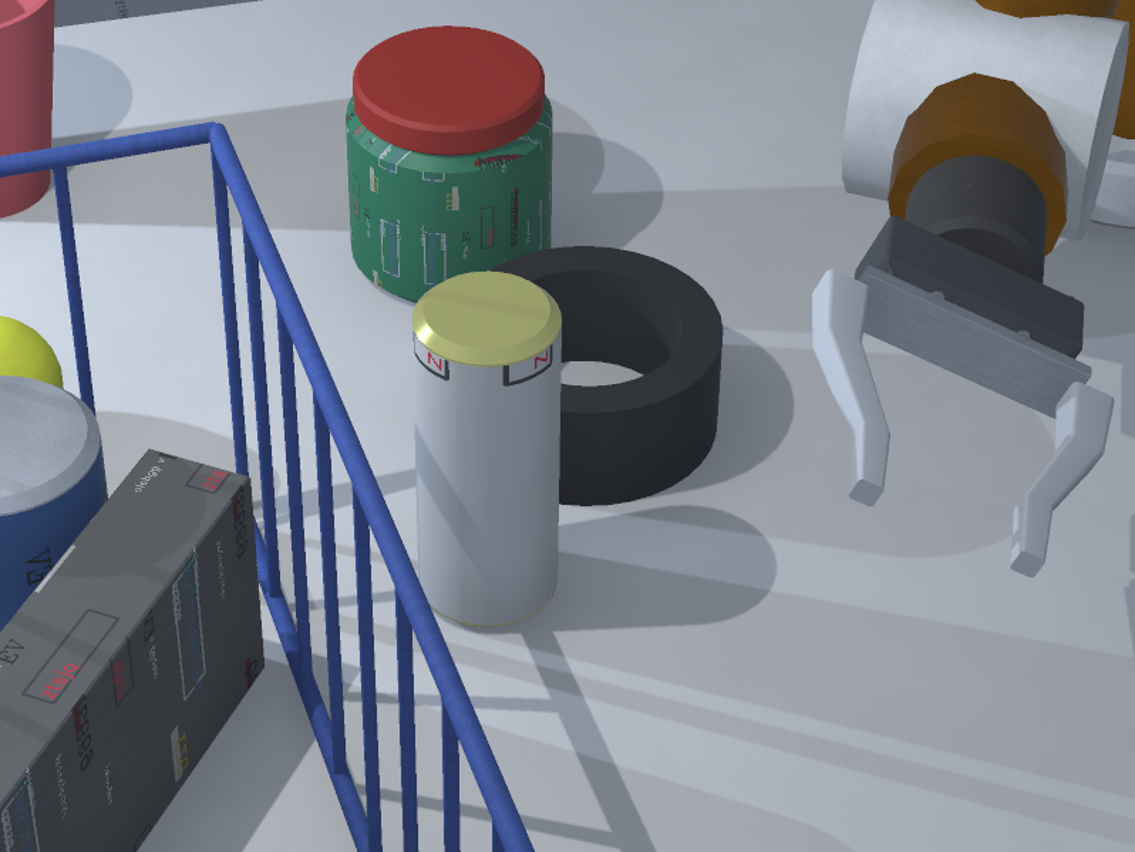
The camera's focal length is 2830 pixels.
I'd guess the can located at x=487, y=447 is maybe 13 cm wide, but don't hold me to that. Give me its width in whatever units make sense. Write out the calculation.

Distance ≈ 102.3 cm
Edges: (416, 449), (559, 449)
Span in the image = 559 − 416 = 143 px
True span = distance × span in the image / focal length = 102.3 × 143 / 2830 = 5.2 cm
